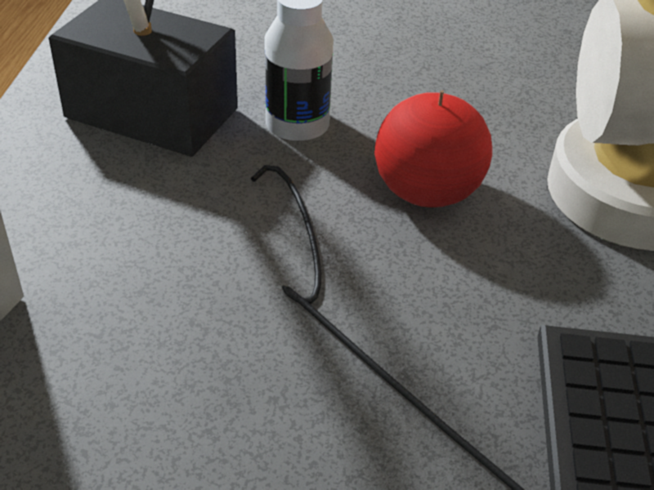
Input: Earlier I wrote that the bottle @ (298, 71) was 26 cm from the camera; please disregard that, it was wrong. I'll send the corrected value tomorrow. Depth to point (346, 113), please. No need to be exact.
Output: 67 cm
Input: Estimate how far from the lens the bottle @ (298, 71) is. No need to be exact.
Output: 60 cm
